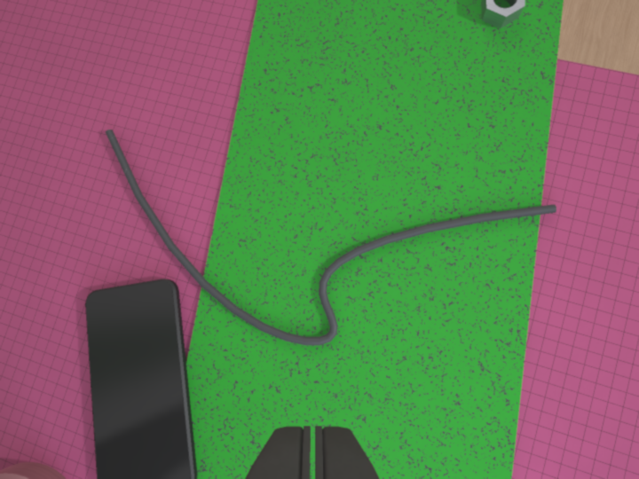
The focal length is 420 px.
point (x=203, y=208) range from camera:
32 centimetres.
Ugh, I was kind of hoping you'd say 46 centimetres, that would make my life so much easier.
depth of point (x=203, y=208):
32 centimetres.
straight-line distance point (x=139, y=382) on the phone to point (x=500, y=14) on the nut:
36 centimetres.
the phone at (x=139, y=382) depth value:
29 centimetres.
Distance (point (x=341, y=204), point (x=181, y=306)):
14 centimetres.
